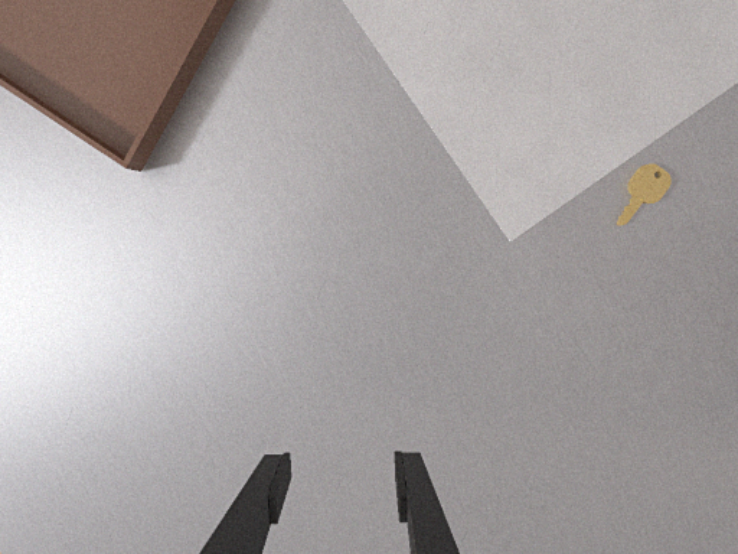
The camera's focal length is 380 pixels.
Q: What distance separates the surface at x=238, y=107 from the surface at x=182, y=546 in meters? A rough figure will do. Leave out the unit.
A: 0.3
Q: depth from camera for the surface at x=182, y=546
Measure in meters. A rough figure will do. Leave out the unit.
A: 0.28
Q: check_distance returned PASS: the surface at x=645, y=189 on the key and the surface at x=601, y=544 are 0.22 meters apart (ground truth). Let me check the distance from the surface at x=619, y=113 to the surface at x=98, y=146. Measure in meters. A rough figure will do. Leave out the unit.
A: 0.28
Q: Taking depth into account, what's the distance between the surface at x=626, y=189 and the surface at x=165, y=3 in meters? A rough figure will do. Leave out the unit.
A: 0.27
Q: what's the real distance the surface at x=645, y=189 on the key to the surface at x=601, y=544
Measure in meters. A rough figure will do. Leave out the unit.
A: 0.22
